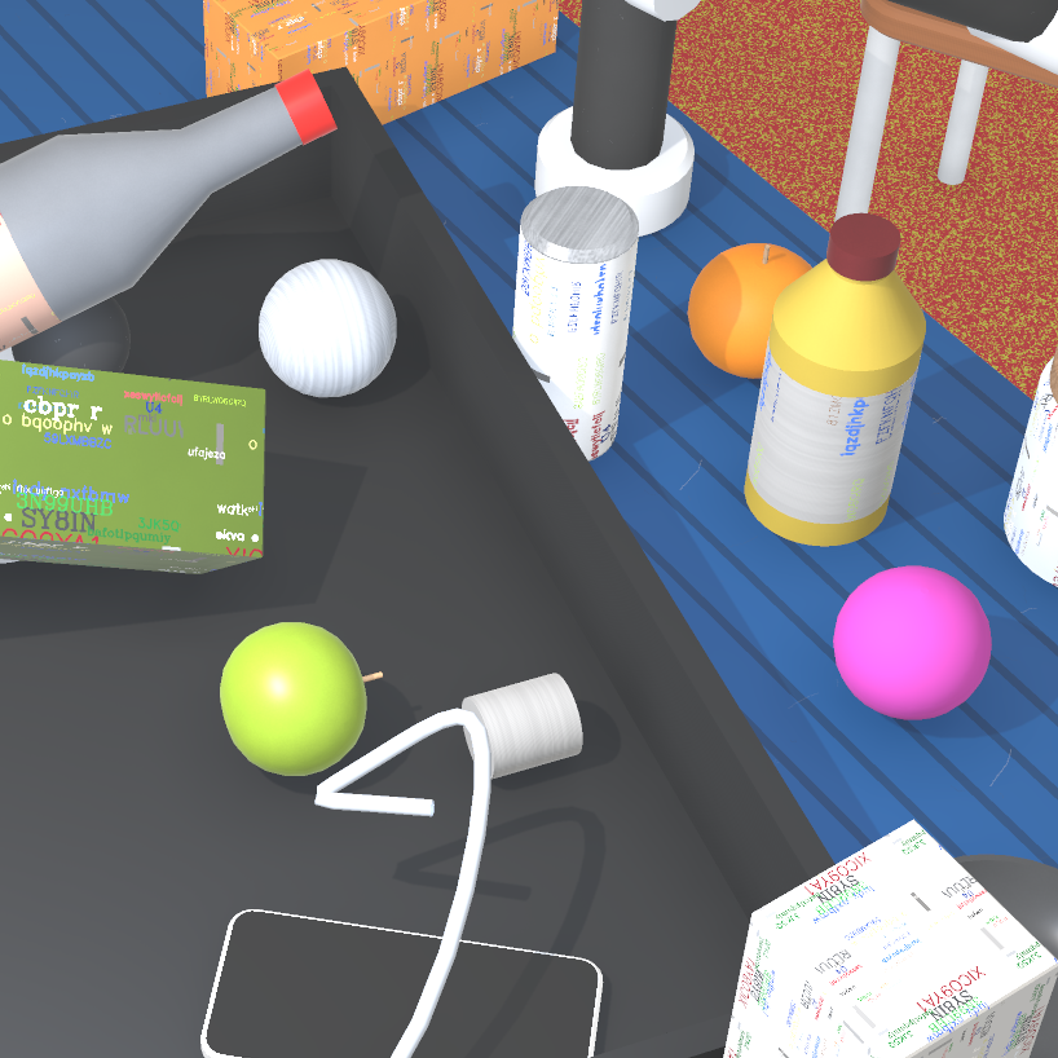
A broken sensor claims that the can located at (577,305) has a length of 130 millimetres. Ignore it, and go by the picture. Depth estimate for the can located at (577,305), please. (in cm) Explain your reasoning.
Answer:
Physical span ≈ 10.7 cm
Edges: (559, 413), (584, 187)
Span in the image = √((584 − 559)² + (413 − 187)²) = 227 px
Focal length ≈ 2710 px
Distance = focal length × physical span ÷ span in the image = 2710 × 10.7 ÷ 227 = 127.7 cm
